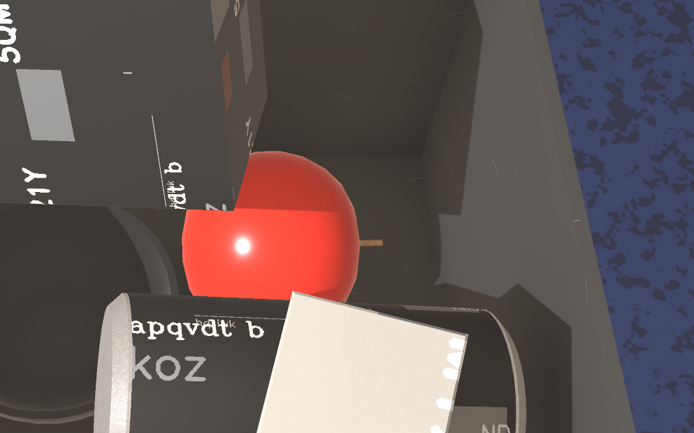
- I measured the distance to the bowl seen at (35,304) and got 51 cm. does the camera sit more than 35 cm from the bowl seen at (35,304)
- Yes
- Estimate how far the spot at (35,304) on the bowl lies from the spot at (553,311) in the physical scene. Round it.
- 23 cm
